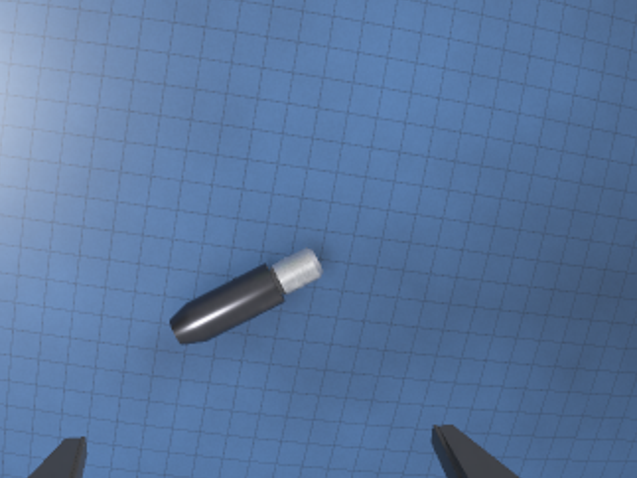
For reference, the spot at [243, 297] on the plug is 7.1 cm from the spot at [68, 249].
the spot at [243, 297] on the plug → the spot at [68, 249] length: 7.1 cm
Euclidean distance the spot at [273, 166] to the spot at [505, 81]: 10 cm
